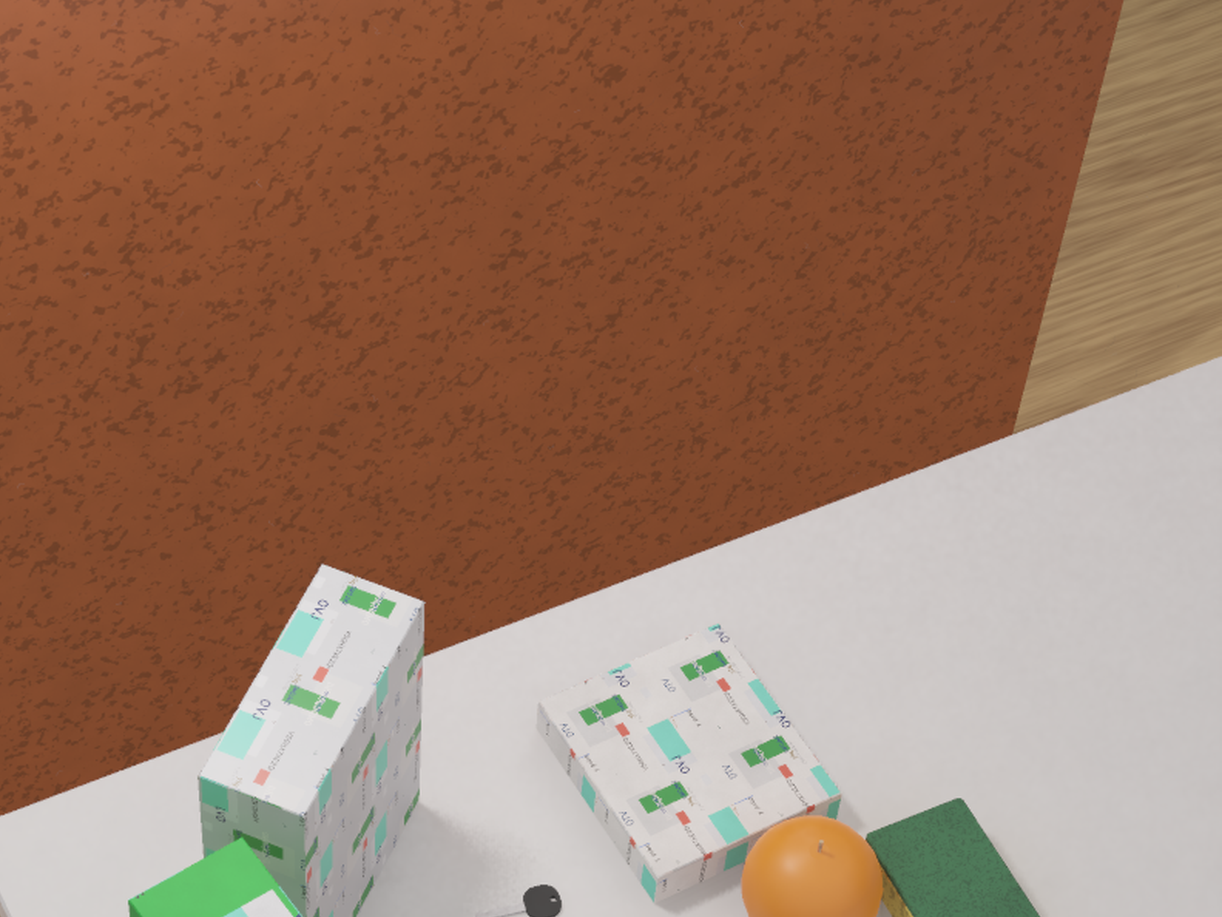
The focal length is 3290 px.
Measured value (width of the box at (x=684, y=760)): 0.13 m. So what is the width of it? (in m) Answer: 0.13 m.
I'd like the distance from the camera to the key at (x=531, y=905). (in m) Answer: About 1.89 m.
